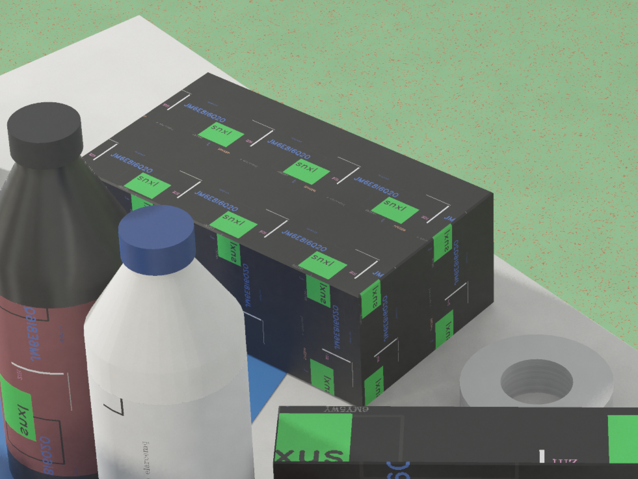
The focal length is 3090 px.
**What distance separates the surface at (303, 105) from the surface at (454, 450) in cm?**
194cm.

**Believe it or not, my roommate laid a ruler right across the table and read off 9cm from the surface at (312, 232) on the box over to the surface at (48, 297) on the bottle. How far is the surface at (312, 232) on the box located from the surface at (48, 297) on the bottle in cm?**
9cm.

